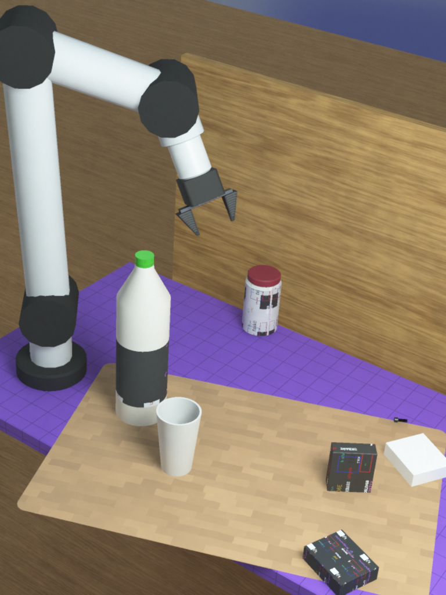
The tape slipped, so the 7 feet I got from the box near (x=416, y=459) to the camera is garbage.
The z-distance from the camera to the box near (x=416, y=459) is 6 feet.
